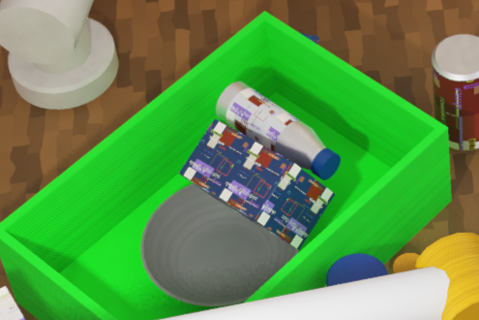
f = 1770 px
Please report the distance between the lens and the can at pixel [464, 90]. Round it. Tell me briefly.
The can at pixel [464, 90] sits 1.8 m from the camera.
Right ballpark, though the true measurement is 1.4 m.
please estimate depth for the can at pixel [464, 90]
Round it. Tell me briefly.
The distance between the lens and the can at pixel [464, 90] is 1.4 m.
